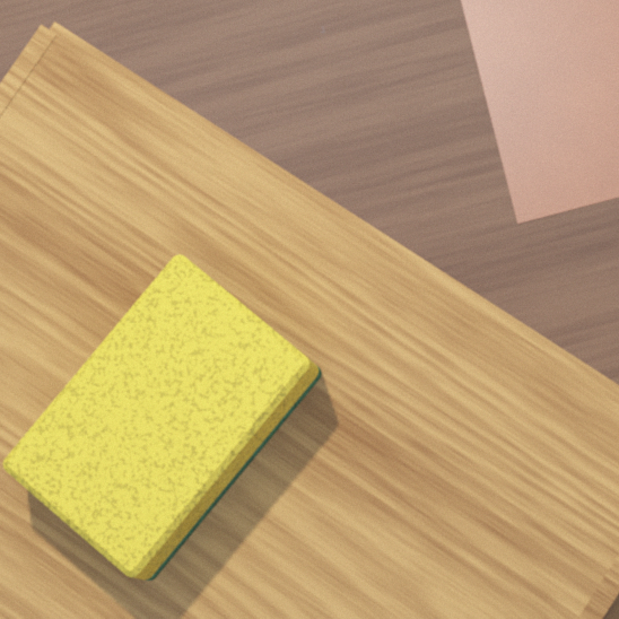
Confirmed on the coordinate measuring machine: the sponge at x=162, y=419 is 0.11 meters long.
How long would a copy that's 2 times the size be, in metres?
0.22 meters.
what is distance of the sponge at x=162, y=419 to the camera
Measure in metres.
1.01 meters.
